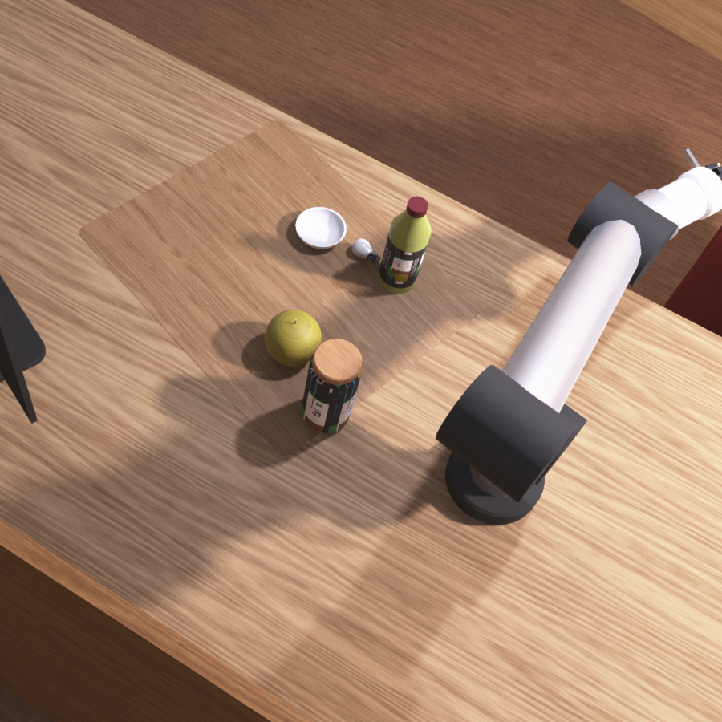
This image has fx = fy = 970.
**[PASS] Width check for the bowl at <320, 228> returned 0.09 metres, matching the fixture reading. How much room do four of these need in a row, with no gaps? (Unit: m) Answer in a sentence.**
Going by the figure you gave, it's 0.36 metres.

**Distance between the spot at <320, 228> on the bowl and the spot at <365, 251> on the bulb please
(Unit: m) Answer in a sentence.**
I get 0.1 metres.

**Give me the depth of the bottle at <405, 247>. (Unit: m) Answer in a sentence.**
The camera is 1.59 metres from the bottle at <405, 247>.

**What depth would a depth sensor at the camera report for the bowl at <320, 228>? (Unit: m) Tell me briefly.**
1.76 metres from the camera.

